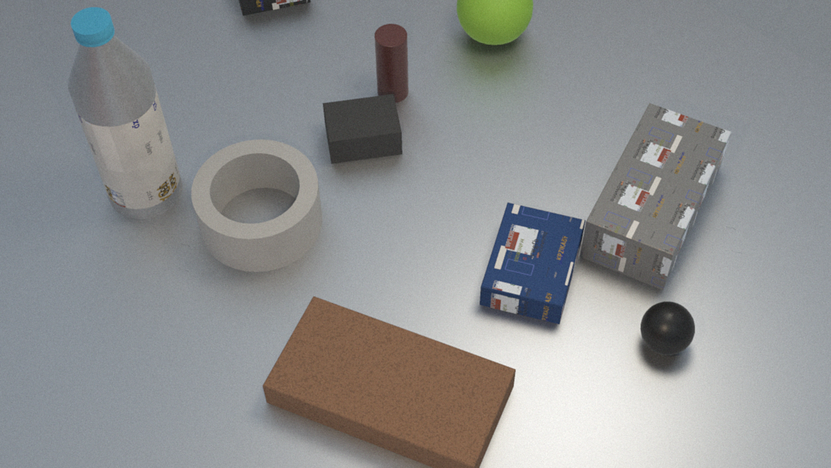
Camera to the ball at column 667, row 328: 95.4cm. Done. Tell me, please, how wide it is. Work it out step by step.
Depth = 95.4 cm (from the question)
Endpoints: (640, 328), (694, 328)
Size in the image = 694 - 640 = 54 px
Focal length ≈ 1150 px
True size = depth · size in the image / focal length = 95.4 · 54 / 1150 = 4.5 cm
